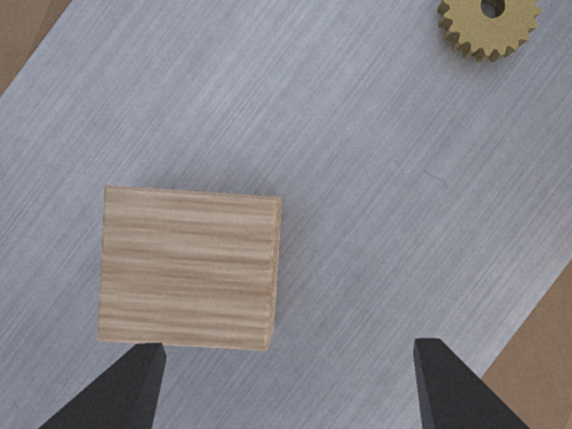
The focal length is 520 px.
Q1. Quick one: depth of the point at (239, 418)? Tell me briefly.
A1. The depth is 7.7in.

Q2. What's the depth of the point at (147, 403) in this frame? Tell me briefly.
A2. Somewhere near 4.1in.

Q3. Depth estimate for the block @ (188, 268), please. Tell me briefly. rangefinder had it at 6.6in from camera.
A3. That's given as 6.6in.

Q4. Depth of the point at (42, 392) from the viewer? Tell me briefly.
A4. It's 8in away.

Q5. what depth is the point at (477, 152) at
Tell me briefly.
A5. 7.5in.

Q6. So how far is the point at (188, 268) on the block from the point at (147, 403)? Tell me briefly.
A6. Straight line: 2.6in.

